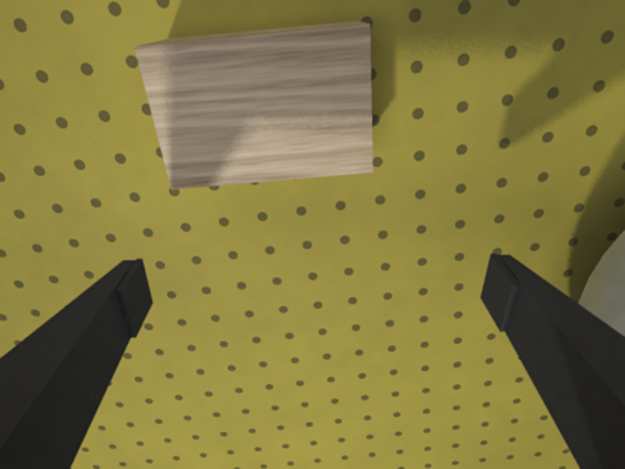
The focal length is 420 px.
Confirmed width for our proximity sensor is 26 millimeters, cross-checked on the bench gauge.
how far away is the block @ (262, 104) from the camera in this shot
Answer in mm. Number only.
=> 138
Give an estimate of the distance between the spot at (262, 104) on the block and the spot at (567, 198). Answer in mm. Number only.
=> 148
